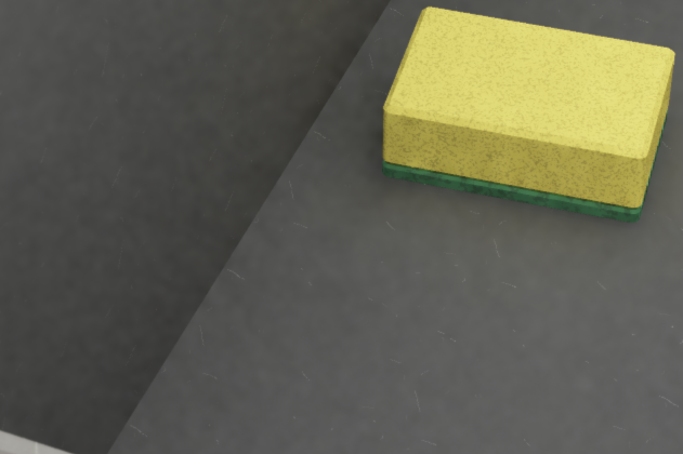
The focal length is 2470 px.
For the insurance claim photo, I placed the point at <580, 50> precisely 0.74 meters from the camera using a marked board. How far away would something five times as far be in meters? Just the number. 3.7
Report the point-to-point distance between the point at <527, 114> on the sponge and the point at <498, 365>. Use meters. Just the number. 0.08
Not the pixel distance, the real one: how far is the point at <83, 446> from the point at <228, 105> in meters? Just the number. 0.104
